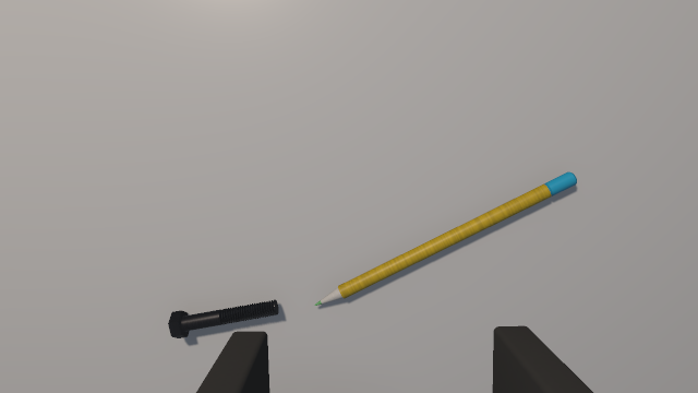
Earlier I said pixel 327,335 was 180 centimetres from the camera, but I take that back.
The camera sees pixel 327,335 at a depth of 24 centimetres.
